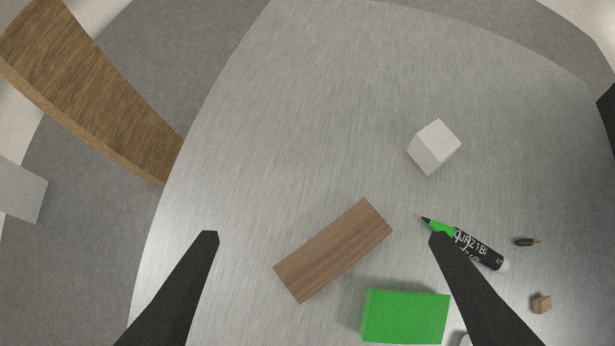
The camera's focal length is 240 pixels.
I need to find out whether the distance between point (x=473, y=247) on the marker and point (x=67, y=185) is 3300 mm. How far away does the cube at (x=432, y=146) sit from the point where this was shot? About 215 mm
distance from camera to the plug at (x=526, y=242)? About 190 mm
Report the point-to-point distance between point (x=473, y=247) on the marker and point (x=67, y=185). About 2594 mm
